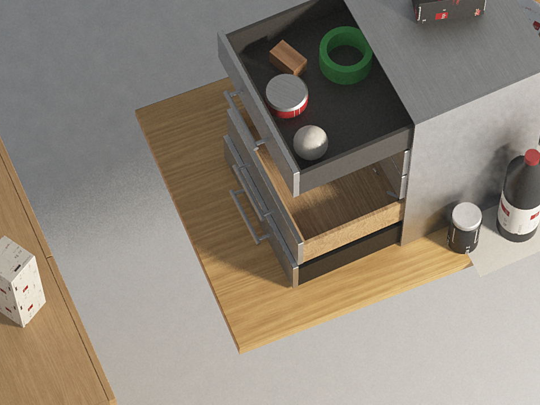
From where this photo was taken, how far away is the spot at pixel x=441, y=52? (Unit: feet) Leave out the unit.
13.3
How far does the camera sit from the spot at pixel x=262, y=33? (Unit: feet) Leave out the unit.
13.6
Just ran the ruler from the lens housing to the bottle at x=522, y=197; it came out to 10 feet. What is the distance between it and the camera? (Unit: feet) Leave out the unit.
10
